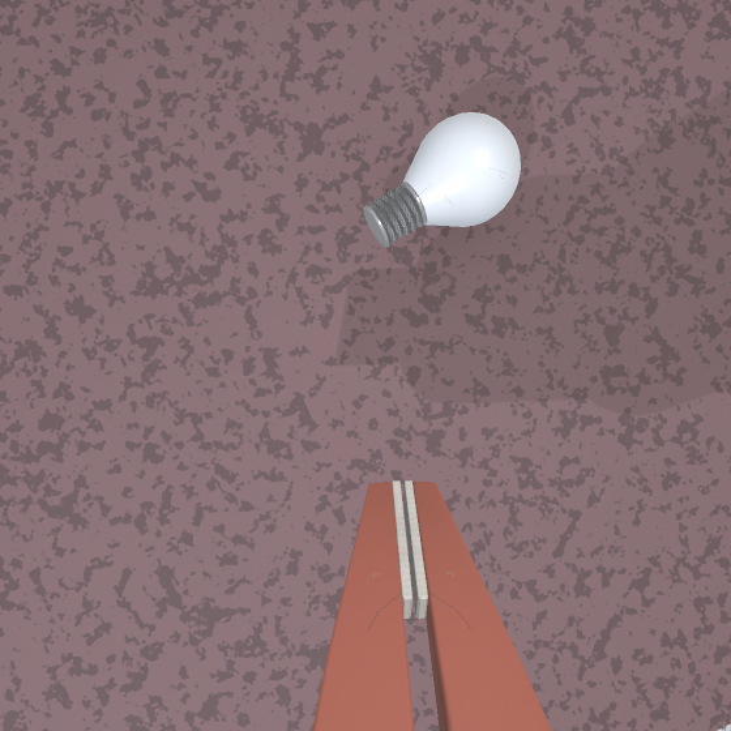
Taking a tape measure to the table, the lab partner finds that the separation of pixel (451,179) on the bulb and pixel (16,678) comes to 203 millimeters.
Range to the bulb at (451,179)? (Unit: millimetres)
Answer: 123
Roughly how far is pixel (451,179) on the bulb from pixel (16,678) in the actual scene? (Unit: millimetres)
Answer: 203
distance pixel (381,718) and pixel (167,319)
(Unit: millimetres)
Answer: 124
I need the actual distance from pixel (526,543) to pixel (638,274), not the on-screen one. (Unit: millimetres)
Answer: 98
